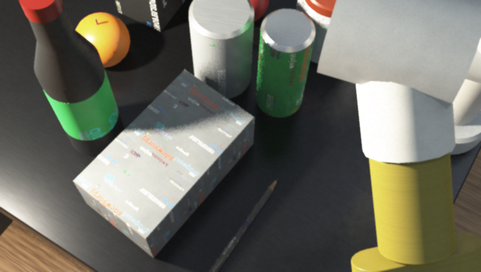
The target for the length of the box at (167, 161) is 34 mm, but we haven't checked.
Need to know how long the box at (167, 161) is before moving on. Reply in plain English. 172 mm end to end.
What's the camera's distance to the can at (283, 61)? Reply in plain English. Looks like 576 mm.
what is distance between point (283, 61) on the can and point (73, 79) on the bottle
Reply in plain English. That's roughly 198 mm.
